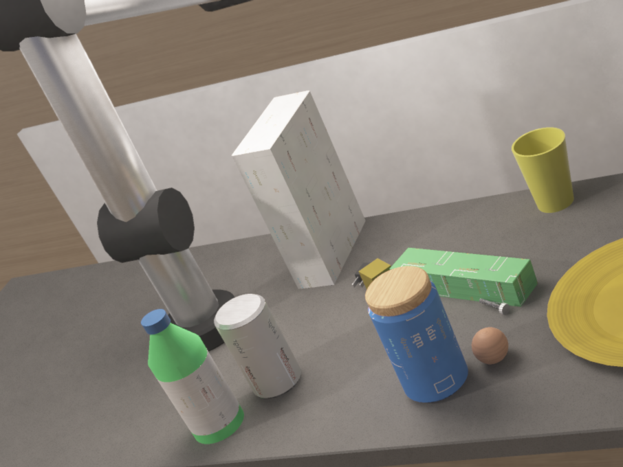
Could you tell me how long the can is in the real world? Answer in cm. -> ~13.3 centimeters
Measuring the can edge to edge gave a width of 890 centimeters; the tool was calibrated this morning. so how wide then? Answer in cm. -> It looks closer to 6.5 centimeters, so I'd double-check that 890 centimeters.
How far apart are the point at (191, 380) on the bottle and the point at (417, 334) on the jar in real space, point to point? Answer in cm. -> ~28 centimeters
